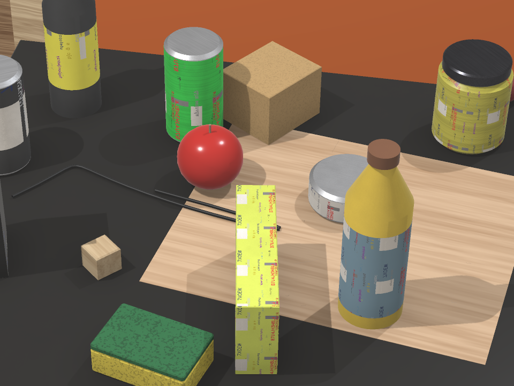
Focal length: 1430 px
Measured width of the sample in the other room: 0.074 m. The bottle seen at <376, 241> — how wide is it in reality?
0.06 m

